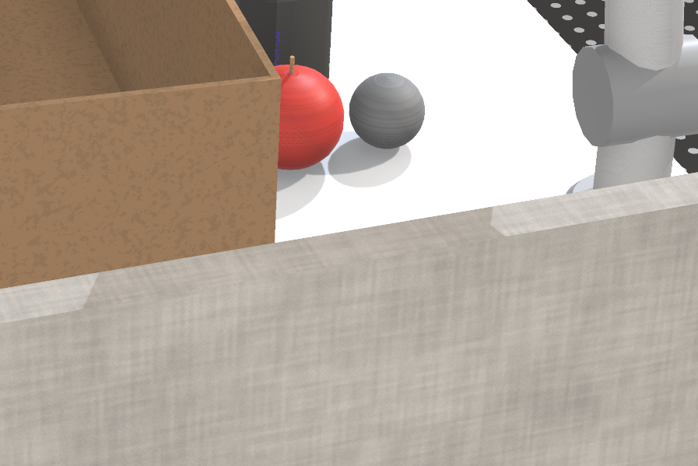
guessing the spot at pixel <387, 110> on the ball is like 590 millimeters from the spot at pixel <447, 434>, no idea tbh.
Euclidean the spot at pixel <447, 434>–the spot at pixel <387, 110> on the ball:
534 millimeters
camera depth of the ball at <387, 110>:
1521 millimeters
